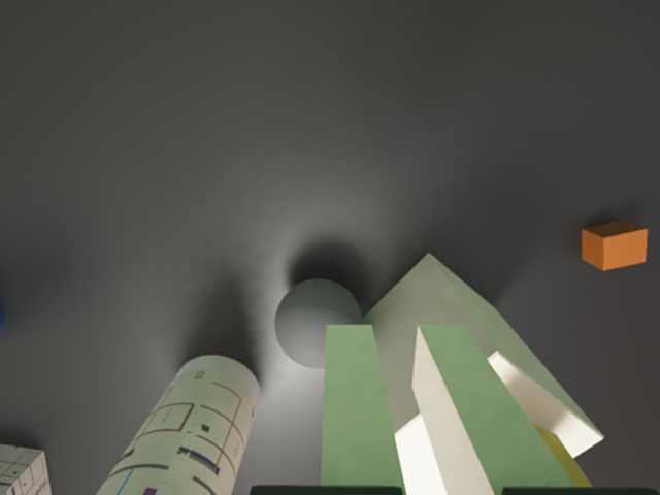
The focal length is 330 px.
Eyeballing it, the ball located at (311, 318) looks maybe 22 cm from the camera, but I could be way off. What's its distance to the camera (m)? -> About 0.173 meters.
